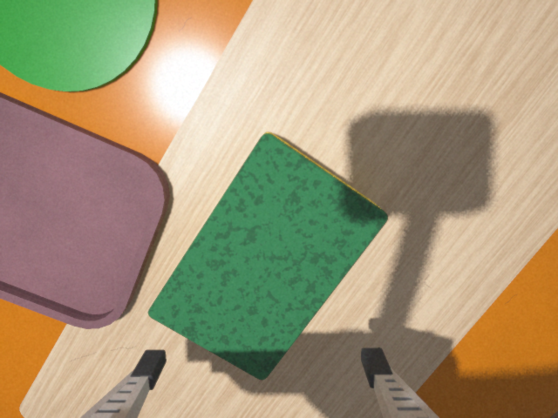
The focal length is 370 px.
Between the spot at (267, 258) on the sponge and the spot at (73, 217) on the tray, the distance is 11 centimeters.
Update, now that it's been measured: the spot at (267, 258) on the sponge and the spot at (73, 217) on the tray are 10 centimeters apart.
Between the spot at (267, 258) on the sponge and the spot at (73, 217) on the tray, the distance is 10 centimeters.
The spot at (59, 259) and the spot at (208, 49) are 13 centimeters apart.
